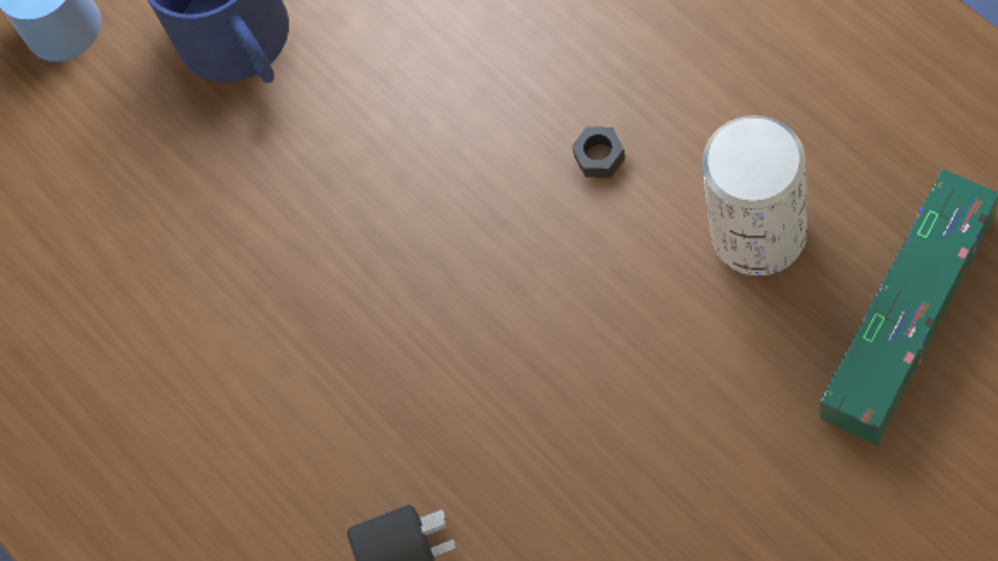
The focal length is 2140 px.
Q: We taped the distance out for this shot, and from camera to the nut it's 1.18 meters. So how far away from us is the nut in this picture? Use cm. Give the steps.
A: Distance from the camera = 118.0 cm (your figure)
So the depth is 118.0 cm.
